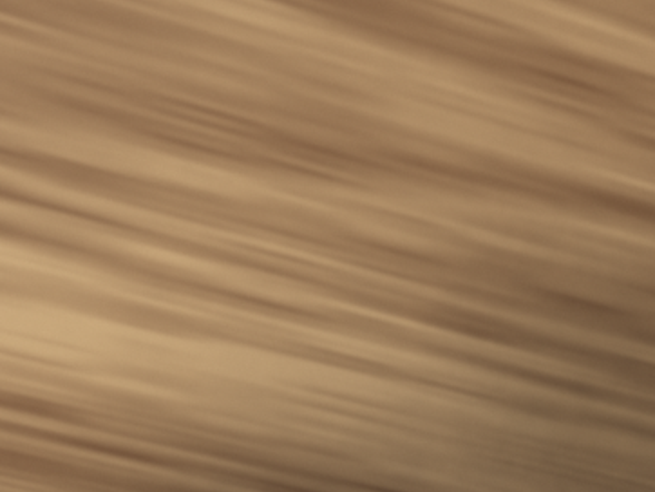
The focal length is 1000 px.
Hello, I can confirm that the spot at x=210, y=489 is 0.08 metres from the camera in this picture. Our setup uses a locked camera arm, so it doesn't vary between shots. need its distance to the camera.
0.08 metres
